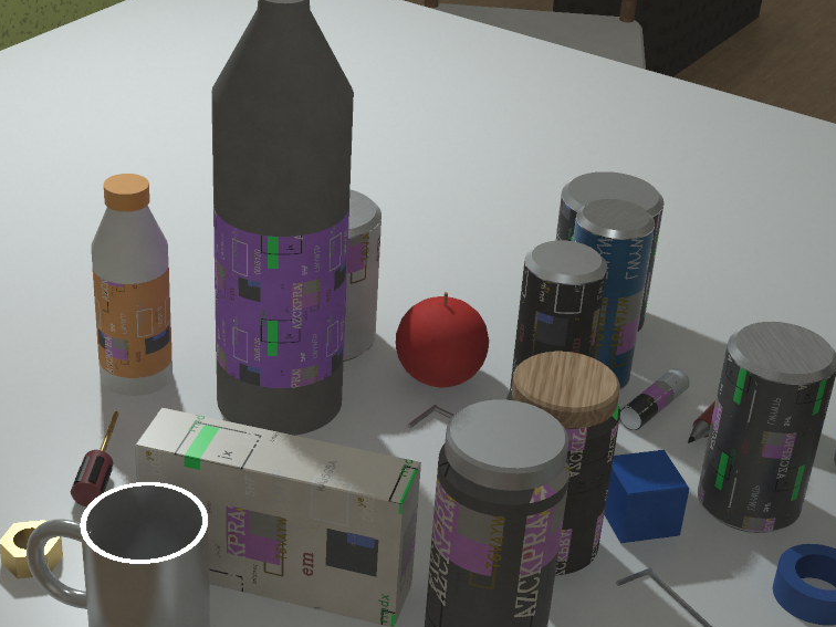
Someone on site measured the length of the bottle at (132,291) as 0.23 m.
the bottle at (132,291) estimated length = 0.23 m.
